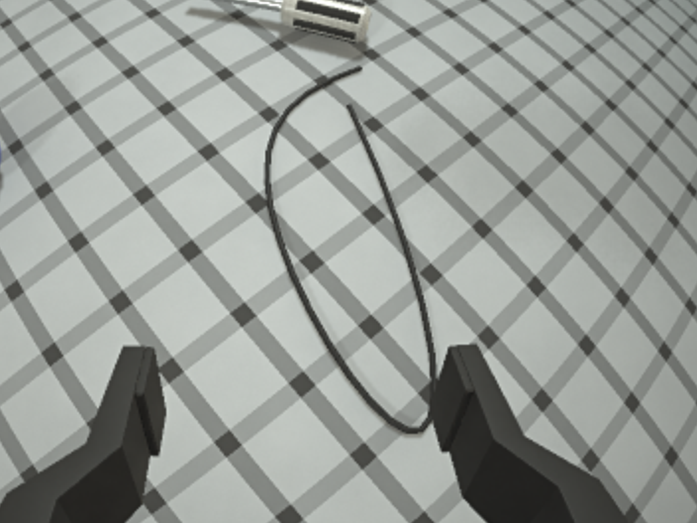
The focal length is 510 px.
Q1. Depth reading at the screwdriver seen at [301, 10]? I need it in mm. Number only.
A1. 285

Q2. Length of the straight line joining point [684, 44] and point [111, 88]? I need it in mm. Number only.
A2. 485

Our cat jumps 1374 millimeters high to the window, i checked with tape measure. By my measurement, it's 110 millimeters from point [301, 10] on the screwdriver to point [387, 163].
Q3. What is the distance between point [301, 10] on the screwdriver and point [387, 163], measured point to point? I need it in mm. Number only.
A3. 110

